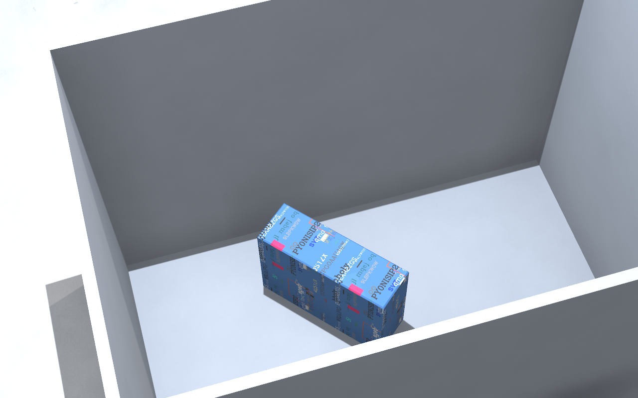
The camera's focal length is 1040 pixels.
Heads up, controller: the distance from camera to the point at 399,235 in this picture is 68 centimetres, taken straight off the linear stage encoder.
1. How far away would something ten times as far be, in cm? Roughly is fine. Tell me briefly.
It works out to 680 centimetres.
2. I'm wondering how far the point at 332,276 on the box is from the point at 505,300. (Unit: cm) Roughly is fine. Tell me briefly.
I get 13 centimetres.
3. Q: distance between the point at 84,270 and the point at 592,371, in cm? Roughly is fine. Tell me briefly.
It comes to 25 centimetres.
